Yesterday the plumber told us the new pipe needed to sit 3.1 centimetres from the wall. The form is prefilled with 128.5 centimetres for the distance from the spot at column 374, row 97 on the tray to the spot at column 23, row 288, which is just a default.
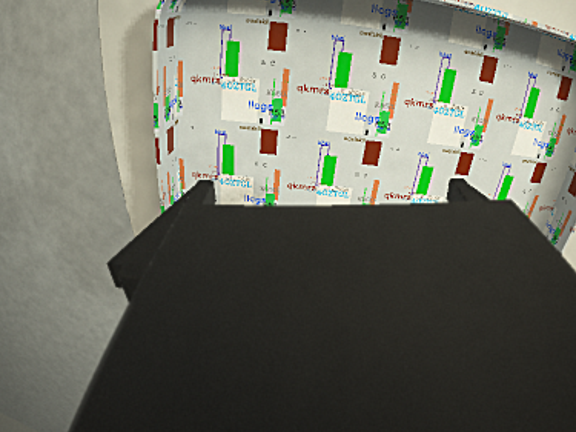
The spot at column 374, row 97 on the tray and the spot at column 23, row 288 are 229.7 centimetres apart.
